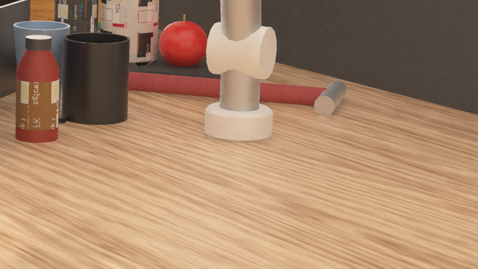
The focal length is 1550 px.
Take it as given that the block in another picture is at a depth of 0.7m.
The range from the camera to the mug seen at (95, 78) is 1.89m.
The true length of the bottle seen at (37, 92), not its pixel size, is 0.12m.
